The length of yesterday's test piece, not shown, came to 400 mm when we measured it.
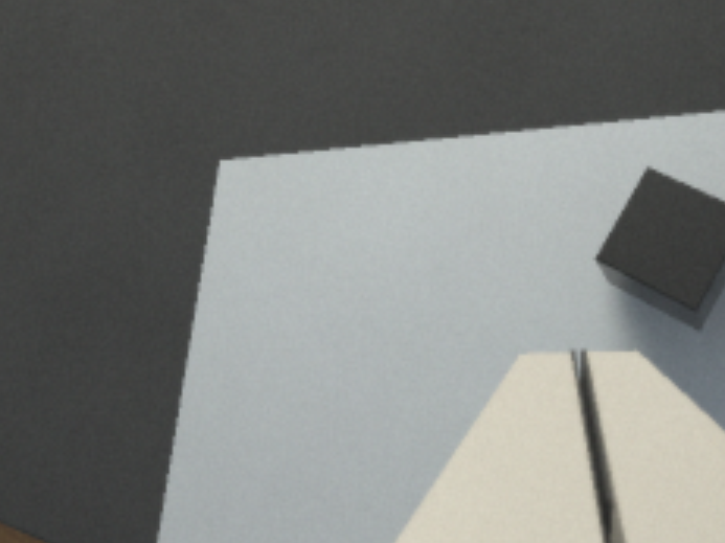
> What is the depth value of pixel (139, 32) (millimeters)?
About 401 mm.
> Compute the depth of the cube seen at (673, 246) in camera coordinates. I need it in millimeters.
About 223 mm.
